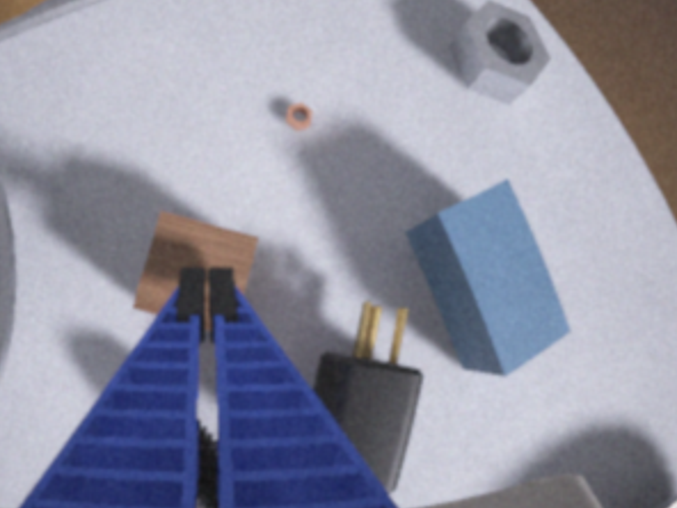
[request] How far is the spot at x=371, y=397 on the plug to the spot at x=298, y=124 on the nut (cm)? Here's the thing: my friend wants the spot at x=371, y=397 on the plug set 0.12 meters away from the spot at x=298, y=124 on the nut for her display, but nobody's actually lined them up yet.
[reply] 10.4
